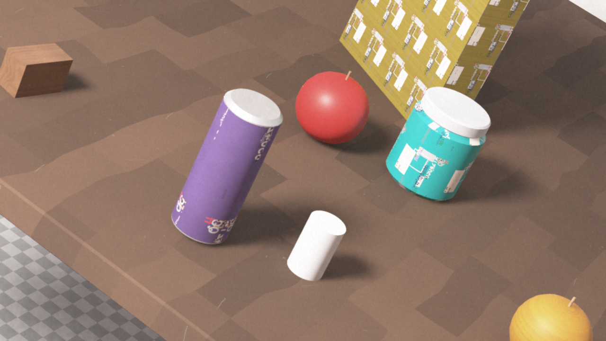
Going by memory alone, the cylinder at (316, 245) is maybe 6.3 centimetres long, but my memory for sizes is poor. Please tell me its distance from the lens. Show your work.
Physical size ≈ 6.2 cm
Edges: (300, 277), (332, 214)
Apparent size = √((332 − 300)² + (277 − 214)²) = 71 px
Focal length ≈ 1340 px
Depth = focal length × physical size ÷ apparent size = 1340 × 6.2 ÷ 71 = 117.0 cm
